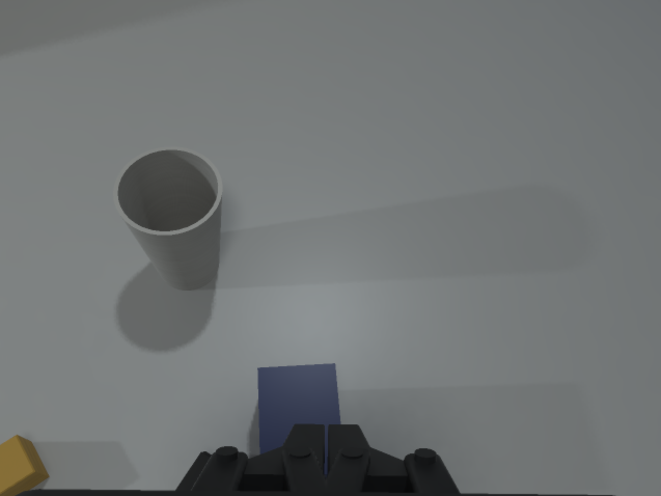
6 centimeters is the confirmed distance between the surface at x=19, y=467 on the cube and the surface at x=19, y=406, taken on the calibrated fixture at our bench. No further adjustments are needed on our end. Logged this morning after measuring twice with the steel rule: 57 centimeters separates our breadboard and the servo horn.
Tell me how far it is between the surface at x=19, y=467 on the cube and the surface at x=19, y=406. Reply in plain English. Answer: In the real scene, the surface at x=19, y=467 on the cube and the surface at x=19, y=406 are separated by 6 centimeters, point to point.
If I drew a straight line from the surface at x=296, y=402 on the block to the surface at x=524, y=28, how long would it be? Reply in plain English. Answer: Going straight from the surface at x=296, y=402 on the block to the surface at x=524, y=28 covers 54 centimeters.
